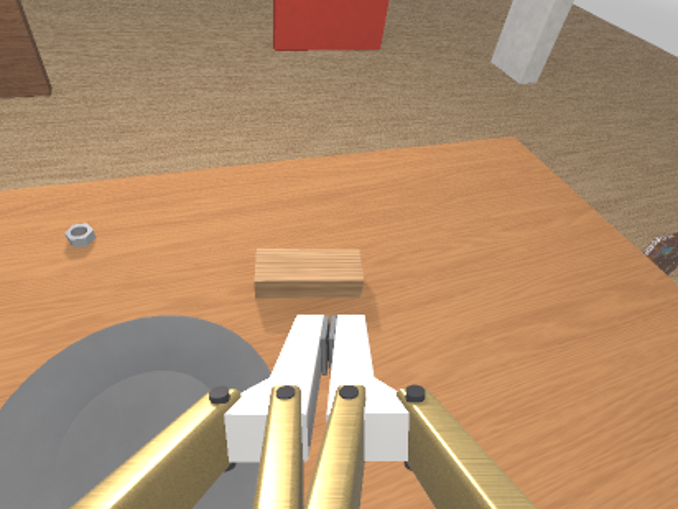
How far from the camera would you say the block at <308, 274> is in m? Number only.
0.37
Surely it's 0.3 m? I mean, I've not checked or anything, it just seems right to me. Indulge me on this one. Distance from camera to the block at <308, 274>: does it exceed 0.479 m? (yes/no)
No
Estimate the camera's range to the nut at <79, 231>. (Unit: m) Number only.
0.398
